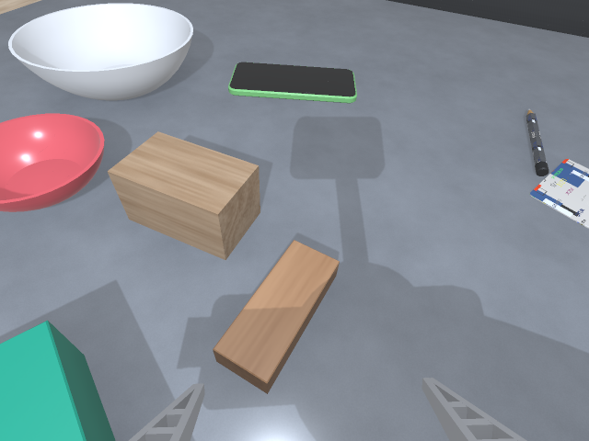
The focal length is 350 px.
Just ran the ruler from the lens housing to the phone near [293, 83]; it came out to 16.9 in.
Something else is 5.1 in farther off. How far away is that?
22 in
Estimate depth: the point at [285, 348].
7.9 in
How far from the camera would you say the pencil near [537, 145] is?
14.3 in
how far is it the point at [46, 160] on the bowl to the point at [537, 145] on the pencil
18.8 in
